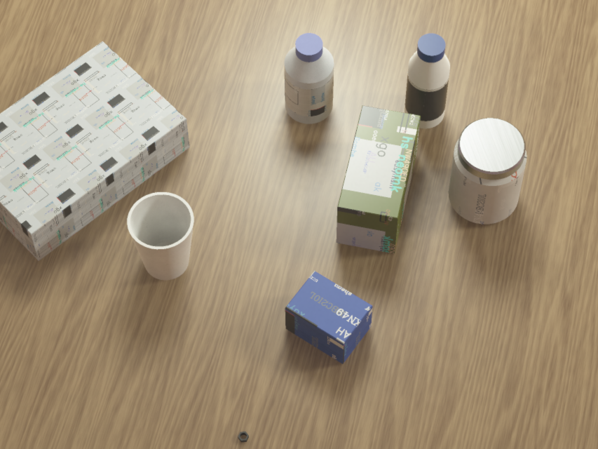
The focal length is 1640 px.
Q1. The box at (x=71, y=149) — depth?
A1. About 1.78 m from the camera.

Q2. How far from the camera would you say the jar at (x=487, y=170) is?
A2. Close to 1.71 m.

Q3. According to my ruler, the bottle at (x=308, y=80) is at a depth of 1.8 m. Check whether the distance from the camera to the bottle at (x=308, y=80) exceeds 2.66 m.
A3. no

